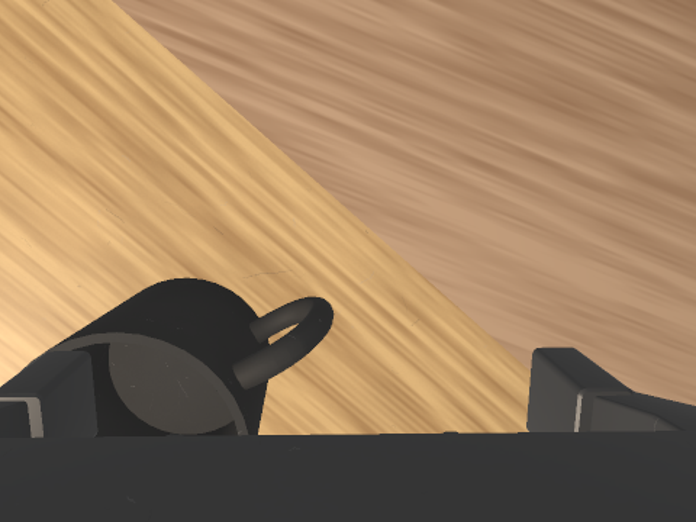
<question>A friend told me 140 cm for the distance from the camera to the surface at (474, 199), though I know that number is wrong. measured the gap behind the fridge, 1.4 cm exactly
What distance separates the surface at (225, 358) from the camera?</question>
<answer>18 cm</answer>
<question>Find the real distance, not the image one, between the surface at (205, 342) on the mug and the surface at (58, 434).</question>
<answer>8 cm</answer>
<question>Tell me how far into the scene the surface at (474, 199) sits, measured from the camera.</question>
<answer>26 cm</answer>
